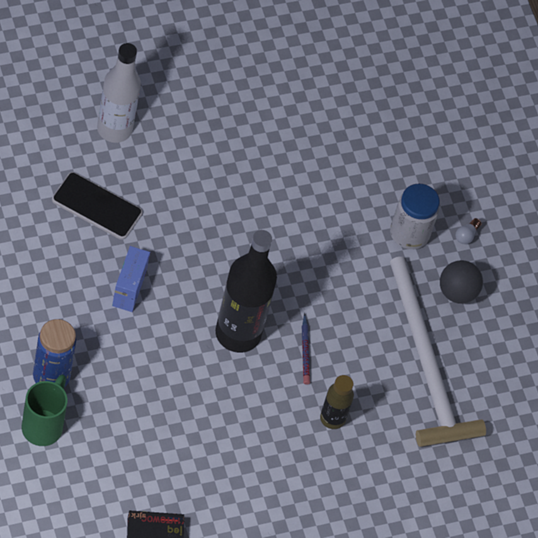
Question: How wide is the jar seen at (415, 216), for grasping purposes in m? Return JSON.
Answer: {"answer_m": 0.07}

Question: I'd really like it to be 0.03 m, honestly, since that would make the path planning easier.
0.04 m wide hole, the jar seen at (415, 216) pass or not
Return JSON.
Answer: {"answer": false}

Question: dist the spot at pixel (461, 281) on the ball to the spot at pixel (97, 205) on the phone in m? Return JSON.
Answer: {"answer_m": 0.61}

